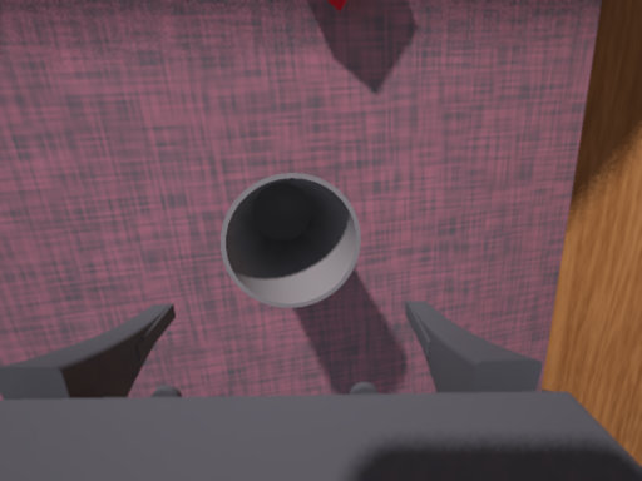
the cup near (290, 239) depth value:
30.6 cm.
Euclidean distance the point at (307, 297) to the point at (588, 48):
36.5 cm.
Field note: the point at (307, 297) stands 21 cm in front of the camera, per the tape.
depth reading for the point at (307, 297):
21 cm.
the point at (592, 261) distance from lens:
52.7 cm.
